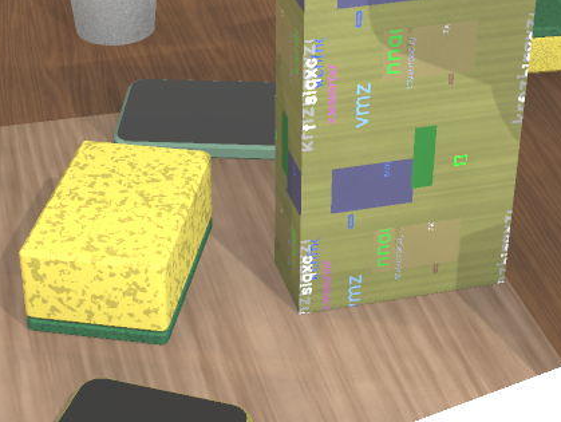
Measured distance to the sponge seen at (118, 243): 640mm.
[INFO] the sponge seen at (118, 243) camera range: 640mm
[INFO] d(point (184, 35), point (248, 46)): 45mm
